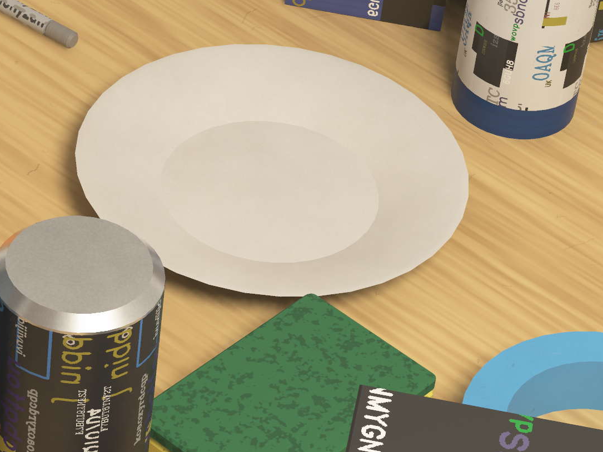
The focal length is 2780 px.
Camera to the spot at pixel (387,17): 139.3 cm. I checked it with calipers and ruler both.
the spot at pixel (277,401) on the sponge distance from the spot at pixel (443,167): 19.2 cm
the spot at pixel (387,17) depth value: 139.3 cm
